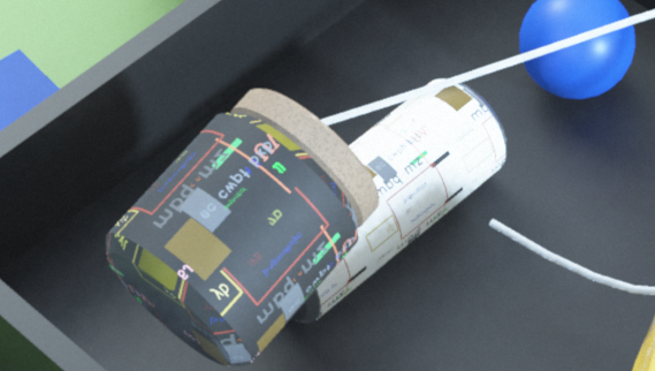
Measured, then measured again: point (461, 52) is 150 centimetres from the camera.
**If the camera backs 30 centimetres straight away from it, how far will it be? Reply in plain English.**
That would be 180 centimetres.

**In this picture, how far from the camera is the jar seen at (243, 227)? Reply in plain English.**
The z-distance from the camera to the jar seen at (243, 227) is 119.9 centimetres.

